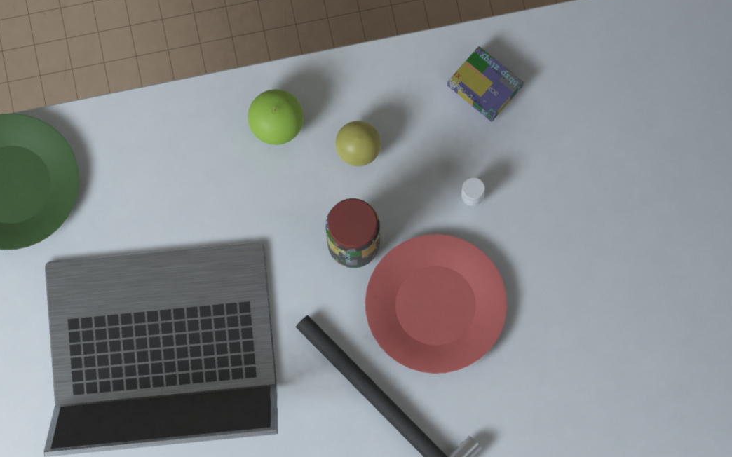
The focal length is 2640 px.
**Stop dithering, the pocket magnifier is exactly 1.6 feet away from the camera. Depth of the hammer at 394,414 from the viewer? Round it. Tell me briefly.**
12 feet or so.

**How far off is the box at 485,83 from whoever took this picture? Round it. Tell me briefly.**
About 13 feet from the camera.

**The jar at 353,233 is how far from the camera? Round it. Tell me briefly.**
Roughly 12 feet.

